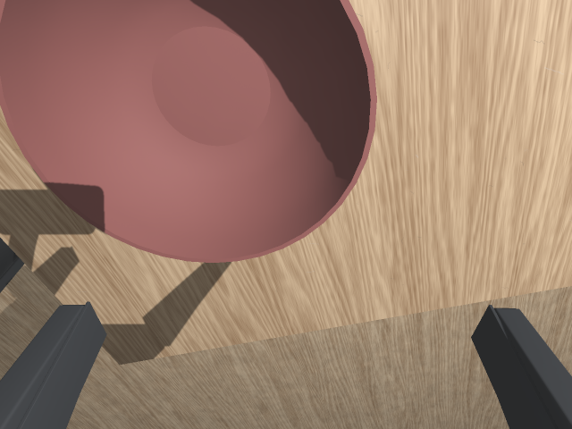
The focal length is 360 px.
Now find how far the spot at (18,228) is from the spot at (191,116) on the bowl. Around 17.8cm.
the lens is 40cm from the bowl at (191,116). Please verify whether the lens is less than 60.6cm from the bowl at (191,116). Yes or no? Yes.
